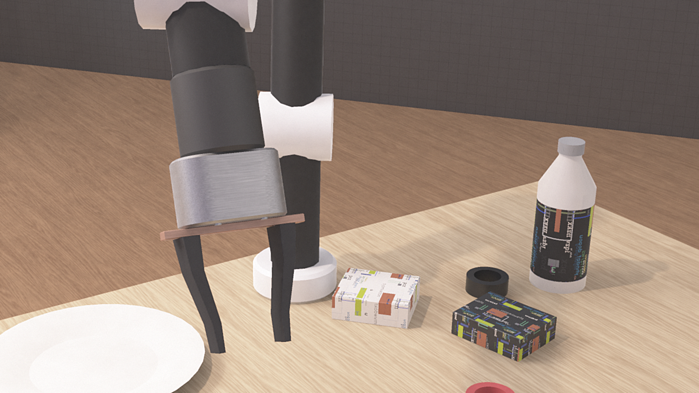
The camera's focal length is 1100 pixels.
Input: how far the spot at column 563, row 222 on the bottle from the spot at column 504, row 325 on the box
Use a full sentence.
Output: The distance from the spot at column 563, row 222 on the bottle to the spot at column 504, row 325 on the box is 16.8 cm.
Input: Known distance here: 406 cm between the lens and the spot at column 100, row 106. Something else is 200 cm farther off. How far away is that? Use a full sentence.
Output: It works out to 606 cm.
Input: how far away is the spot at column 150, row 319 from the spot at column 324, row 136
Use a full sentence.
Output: Going straight from the spot at column 324, row 136 to the spot at column 150, row 319 covers 27 cm.
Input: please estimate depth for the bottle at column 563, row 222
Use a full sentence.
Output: Seen from the camera, the bottle at column 563, row 222 lies at a depth of 124.8 cm.
